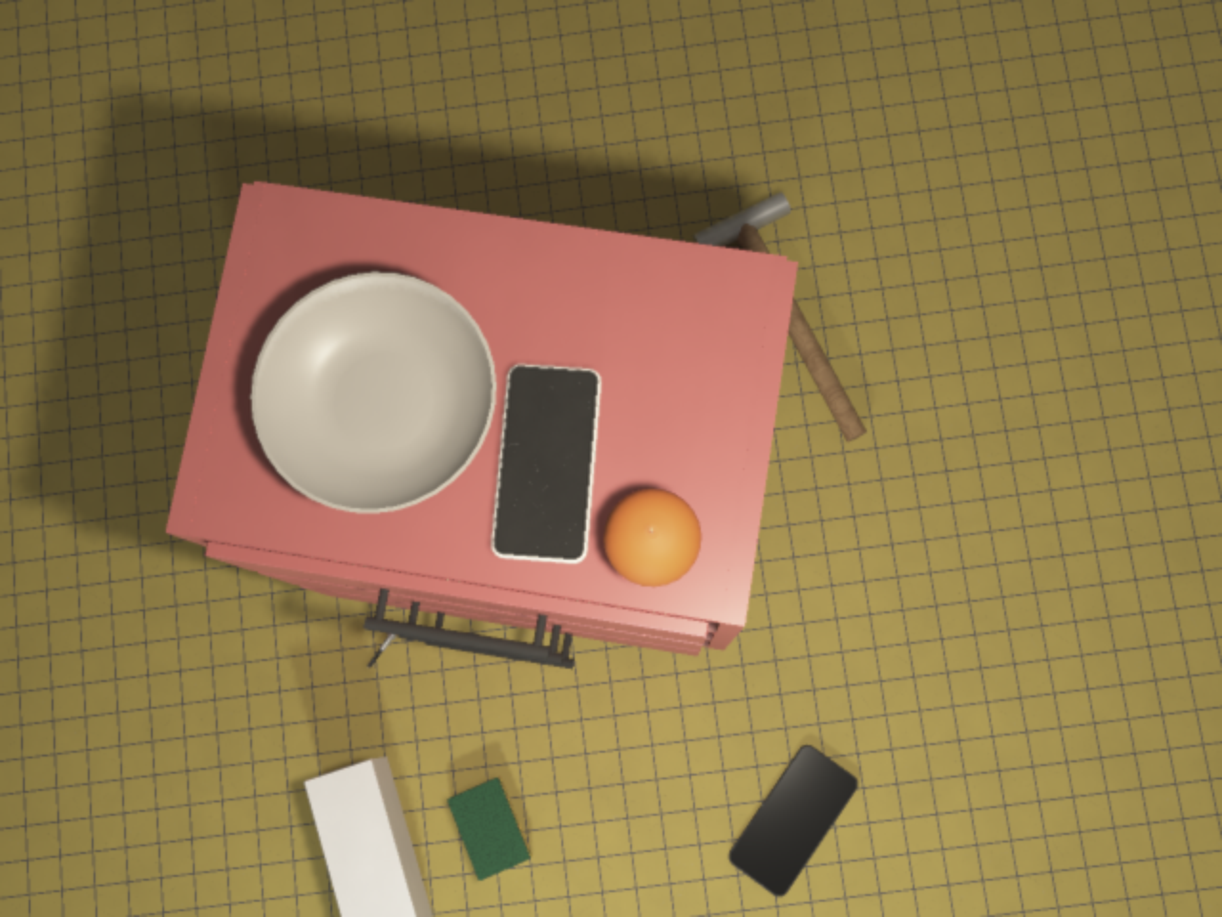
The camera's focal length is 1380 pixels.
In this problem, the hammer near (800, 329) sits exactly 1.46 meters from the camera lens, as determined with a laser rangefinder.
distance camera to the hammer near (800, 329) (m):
1.46
